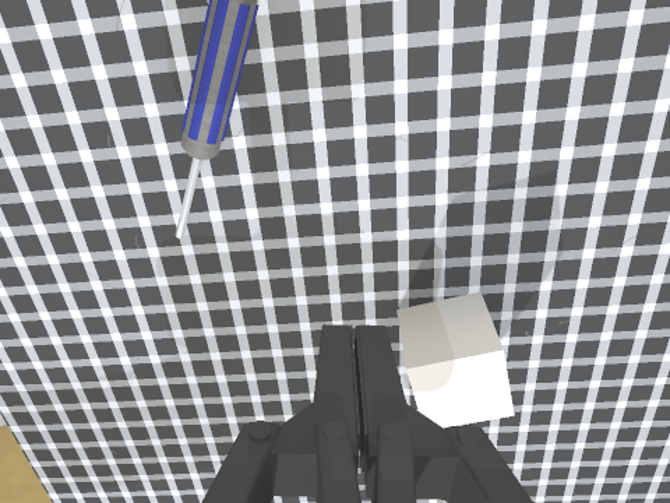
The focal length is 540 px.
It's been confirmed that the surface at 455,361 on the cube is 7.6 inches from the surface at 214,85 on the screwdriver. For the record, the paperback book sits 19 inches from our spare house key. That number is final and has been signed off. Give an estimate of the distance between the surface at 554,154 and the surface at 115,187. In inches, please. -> 9.7 inches
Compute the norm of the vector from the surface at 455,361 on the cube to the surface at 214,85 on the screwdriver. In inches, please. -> 7.6 inches
